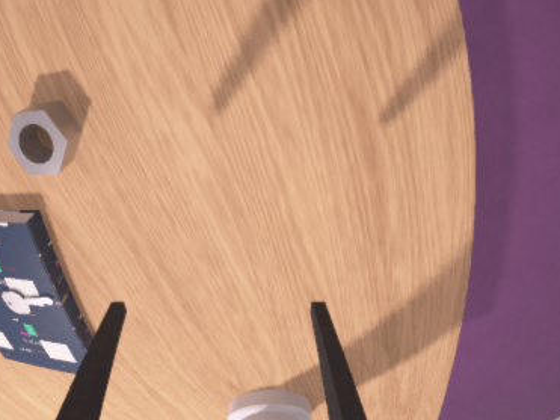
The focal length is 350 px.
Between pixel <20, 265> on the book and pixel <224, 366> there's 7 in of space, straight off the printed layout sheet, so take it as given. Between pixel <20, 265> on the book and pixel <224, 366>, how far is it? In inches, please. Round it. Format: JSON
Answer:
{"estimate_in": 7}
